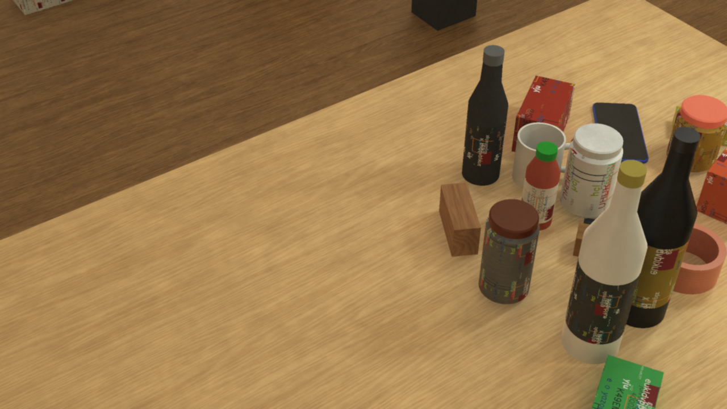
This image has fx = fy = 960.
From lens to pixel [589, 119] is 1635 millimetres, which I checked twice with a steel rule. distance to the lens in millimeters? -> 1635 millimetres
